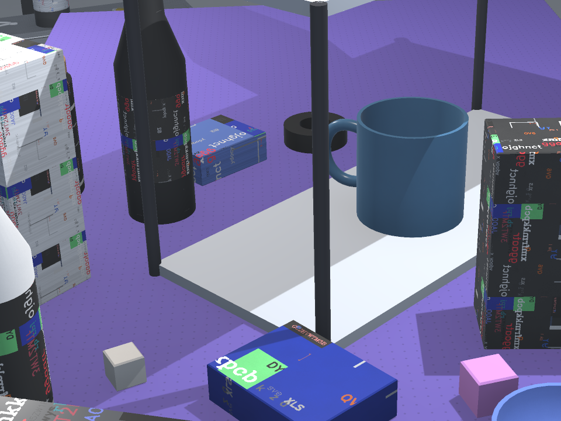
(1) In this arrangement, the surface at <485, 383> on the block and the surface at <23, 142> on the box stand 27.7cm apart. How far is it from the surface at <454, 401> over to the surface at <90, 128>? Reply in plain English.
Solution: Straight line: 44cm.
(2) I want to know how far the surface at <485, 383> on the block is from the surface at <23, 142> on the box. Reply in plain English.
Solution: It's 27.7cm.
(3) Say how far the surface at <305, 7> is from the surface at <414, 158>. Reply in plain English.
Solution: It comes to 18.6cm.
